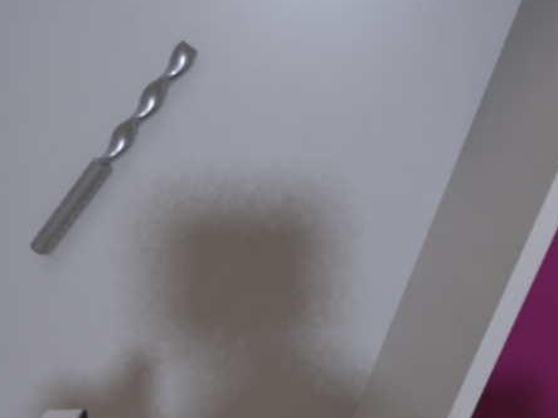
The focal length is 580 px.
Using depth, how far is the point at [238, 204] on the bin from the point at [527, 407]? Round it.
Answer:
About 0.13 m
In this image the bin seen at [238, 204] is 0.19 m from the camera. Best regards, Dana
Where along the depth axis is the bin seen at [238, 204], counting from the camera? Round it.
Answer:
0.19 m
